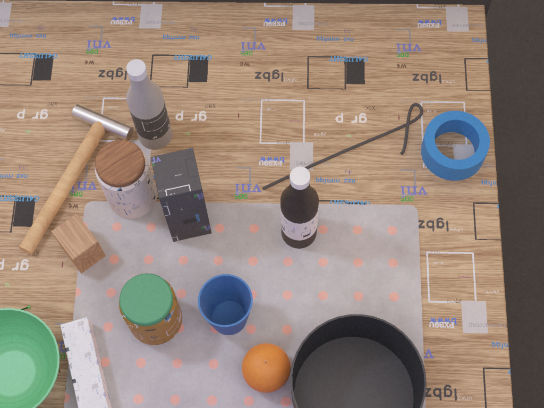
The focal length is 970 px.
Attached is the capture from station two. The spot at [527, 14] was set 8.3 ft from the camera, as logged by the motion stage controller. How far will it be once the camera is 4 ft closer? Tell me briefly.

That would be 4.3 ft.

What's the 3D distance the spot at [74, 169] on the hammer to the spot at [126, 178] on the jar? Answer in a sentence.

The straight-line distance between the spot at [74, 169] on the hammer and the spot at [126, 178] on the jar is 0.6 ft.

